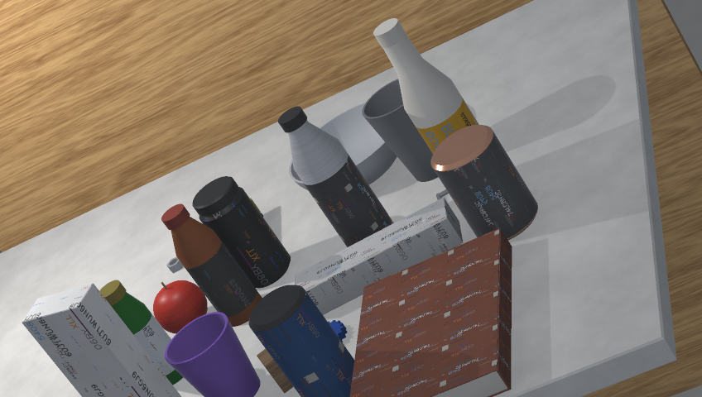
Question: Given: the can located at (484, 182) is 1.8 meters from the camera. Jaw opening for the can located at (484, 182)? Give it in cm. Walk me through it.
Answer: Distance ~ 180.0 cm, as given
Edges: (455, 203), (514, 165)
Apparent size = sqrt((514 - 455)**2 + (203 - 165)**2) = 70 px
Focal length ~ 1740 px
Real size = distance * apparent size / focal length = 180.0 * 70 / 1740 = 7.2 cm
